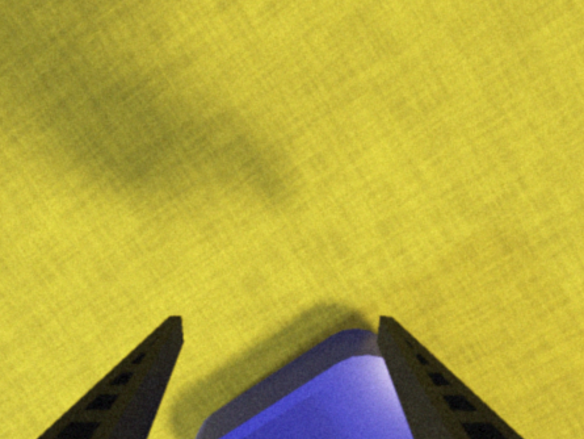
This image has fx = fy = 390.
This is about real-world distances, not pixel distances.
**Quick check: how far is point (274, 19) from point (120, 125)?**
11.1 cm.

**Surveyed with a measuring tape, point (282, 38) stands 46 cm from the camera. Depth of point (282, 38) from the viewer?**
46 cm.

